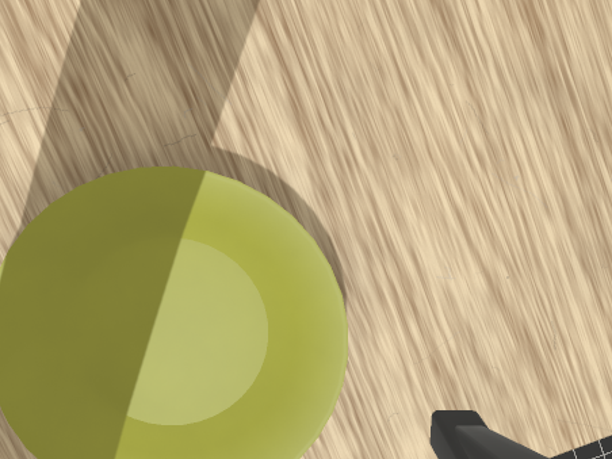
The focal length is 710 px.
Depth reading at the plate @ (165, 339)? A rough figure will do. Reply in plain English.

I'd say 40 cm.

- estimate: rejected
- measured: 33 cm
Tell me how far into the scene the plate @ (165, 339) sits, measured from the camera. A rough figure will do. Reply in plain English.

33 cm.

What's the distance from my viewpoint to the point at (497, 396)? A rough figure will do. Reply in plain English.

36 cm.

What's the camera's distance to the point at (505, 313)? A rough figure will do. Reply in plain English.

That's 35 cm.

